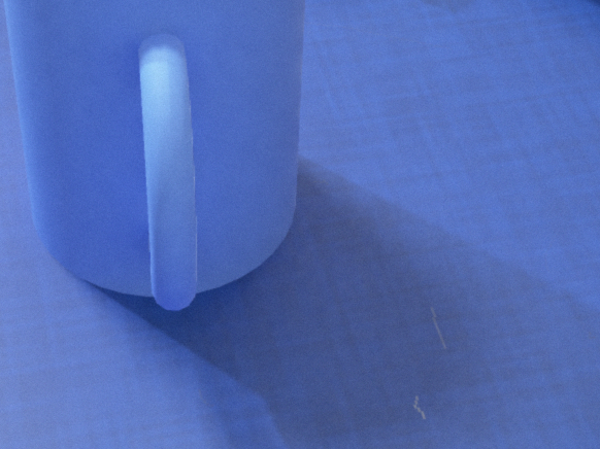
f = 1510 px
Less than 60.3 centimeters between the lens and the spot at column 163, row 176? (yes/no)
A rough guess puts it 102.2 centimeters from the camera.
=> Yes.
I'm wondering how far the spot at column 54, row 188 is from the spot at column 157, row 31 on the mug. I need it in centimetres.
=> 6.4 centimeters.
